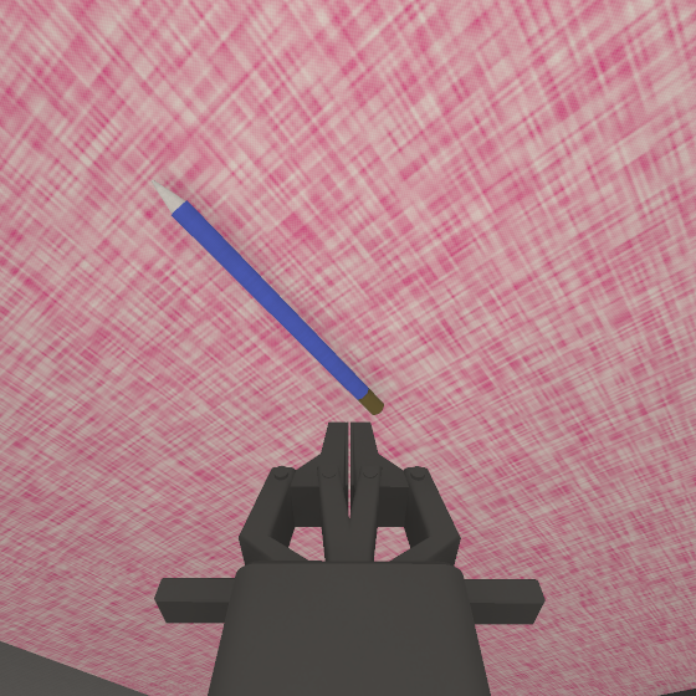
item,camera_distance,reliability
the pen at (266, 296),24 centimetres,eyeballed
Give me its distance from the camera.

approximately 18.3 centimetres

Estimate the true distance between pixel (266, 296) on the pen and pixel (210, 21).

approximately 9.8 centimetres

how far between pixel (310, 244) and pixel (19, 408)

approximately 19.7 centimetres

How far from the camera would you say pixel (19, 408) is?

approximately 23.5 centimetres

